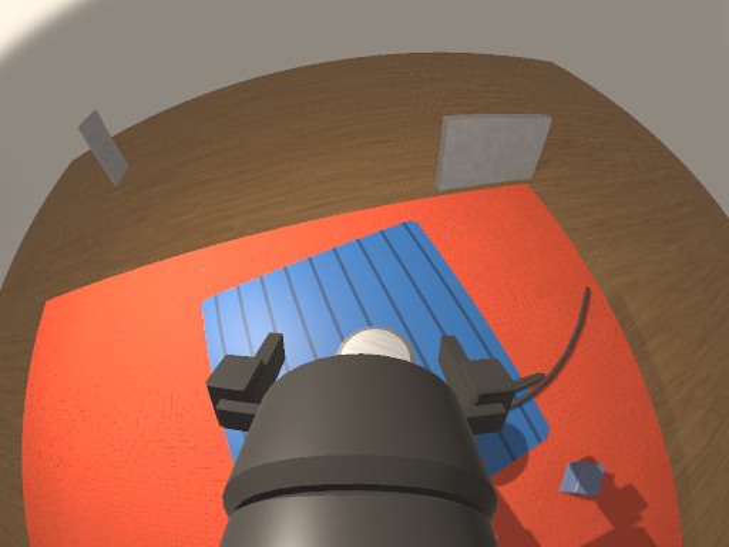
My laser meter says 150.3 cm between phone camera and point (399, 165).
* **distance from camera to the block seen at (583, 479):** 14.6 cm
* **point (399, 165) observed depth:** 150.3 cm
